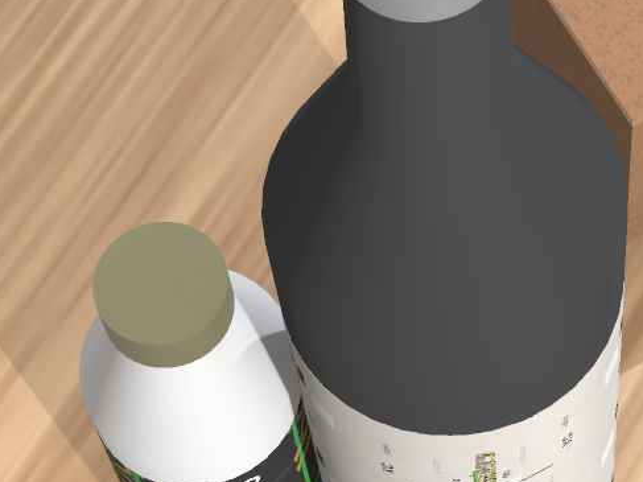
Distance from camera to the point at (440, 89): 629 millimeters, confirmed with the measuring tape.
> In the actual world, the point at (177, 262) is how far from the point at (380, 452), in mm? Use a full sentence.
A string stretched from the point at (177, 262) to the point at (380, 452) would measure 86mm.
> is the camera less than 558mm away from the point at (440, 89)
No.
